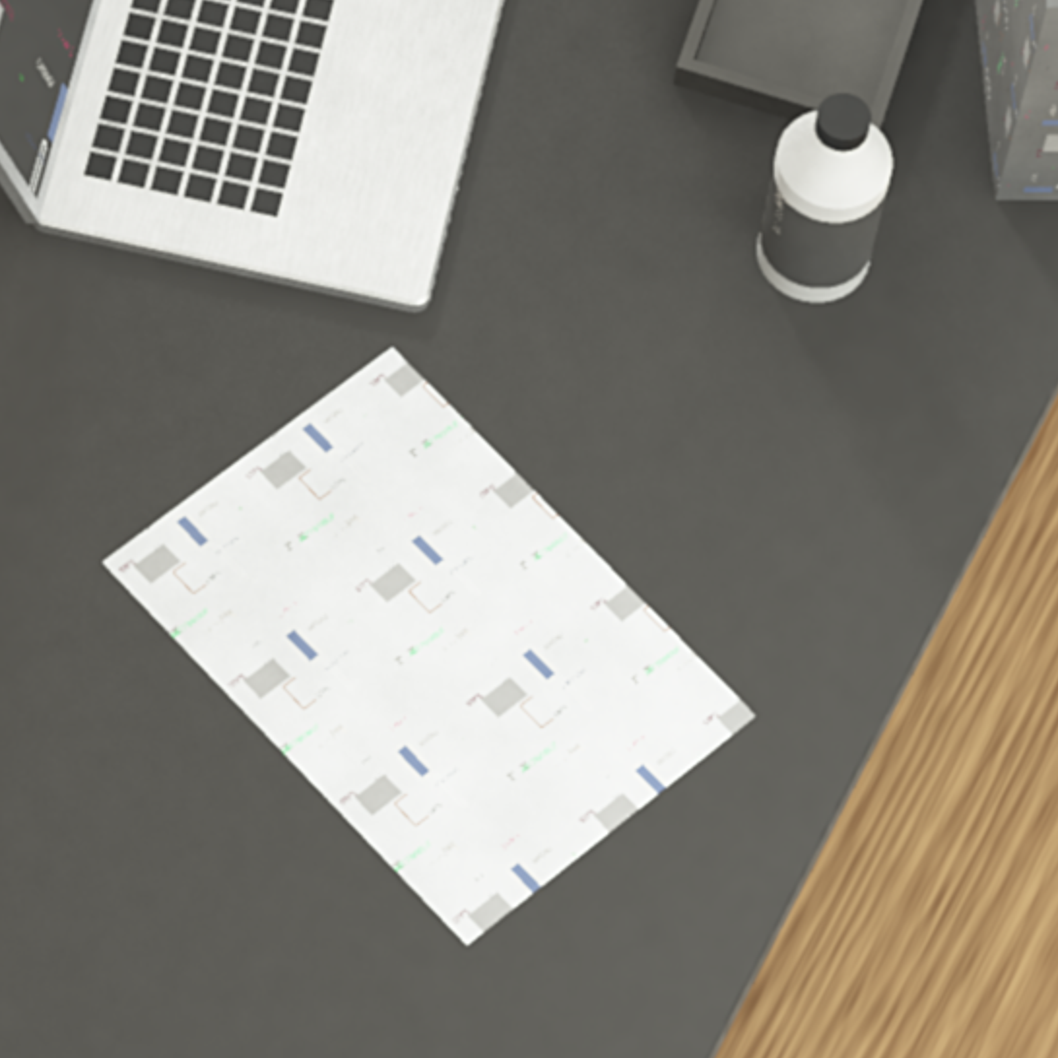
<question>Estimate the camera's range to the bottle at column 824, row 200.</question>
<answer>3.88 meters</answer>
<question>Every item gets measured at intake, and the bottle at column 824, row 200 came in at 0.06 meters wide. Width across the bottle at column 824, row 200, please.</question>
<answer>0.06 meters</answer>
